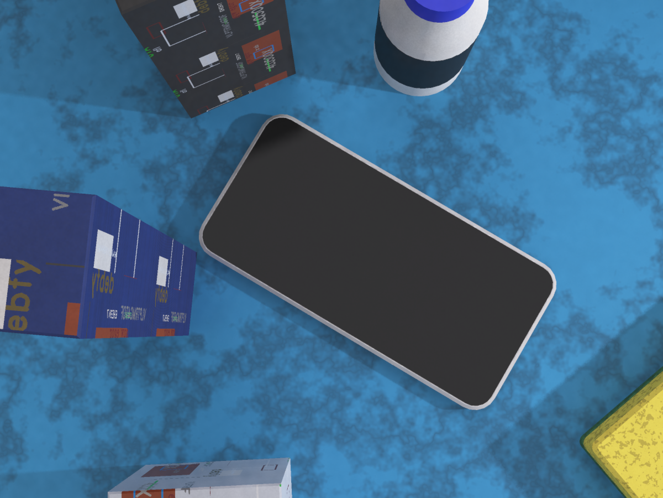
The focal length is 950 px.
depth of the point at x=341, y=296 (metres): 0.442
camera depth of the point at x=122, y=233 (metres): 0.295
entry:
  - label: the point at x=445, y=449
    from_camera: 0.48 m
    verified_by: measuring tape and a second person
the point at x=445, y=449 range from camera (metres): 0.48
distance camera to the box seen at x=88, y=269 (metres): 0.28
